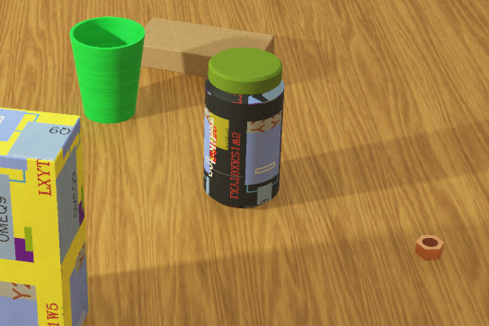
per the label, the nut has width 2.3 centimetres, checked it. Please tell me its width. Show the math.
Physical size ≈ 2.3 cm, as given
There's nothing to calculate: the width is 2.3 cm.
